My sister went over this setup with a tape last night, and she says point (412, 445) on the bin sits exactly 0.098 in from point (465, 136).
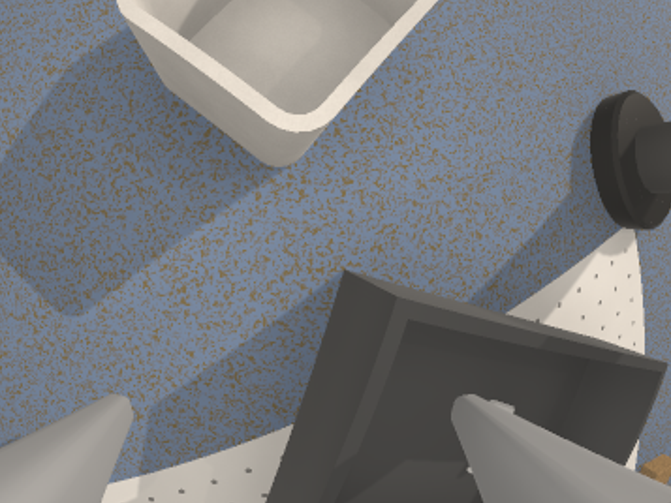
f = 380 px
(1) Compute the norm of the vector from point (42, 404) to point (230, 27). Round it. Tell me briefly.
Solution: 8 in
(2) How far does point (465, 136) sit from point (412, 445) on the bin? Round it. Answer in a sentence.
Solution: It looks closer to 6 in, so I'd double-check that 0.098 in.
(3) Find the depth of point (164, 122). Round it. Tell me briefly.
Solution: Depth: 5 in.
